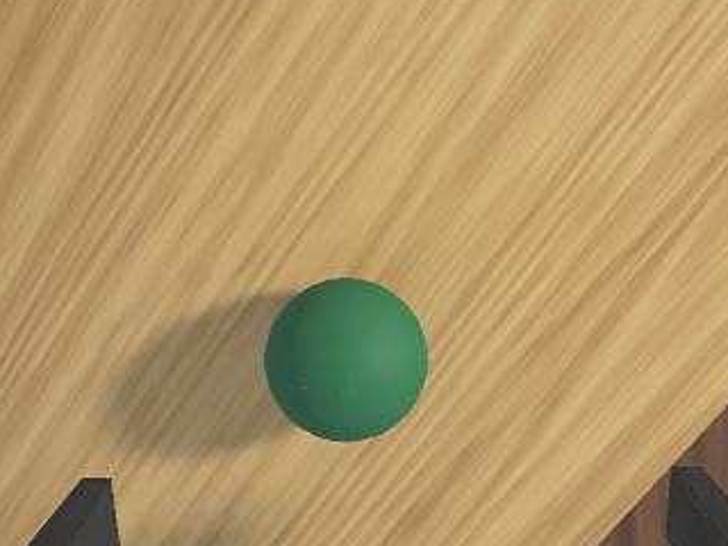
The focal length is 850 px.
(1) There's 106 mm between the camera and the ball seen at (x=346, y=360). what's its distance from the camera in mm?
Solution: 106 mm
